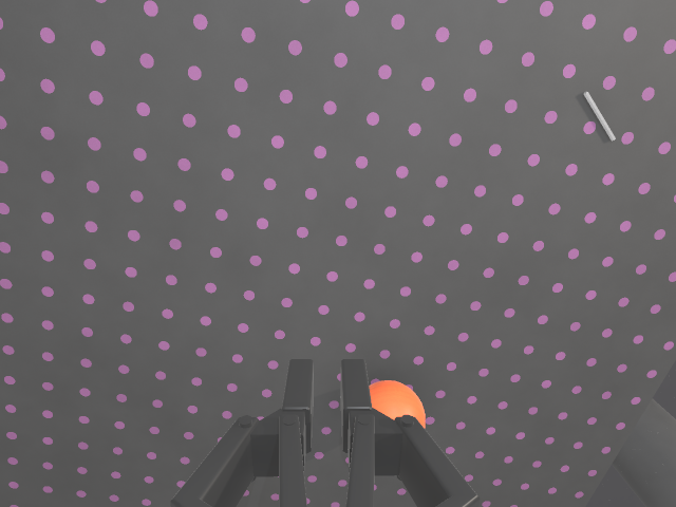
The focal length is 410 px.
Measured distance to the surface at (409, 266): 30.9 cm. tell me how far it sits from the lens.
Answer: 30.9 cm
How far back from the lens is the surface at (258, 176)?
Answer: 28.1 cm
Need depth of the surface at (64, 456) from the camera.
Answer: 35.9 cm
